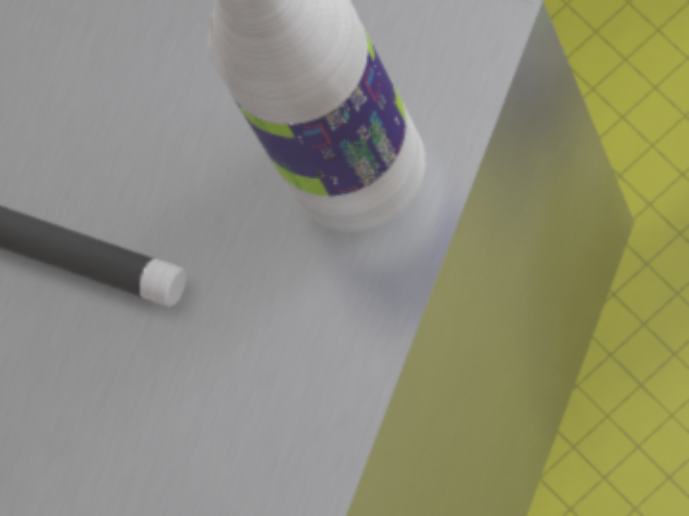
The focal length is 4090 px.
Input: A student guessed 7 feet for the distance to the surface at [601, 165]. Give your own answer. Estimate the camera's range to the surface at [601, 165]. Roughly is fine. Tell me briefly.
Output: Somewhere near 6 feet.
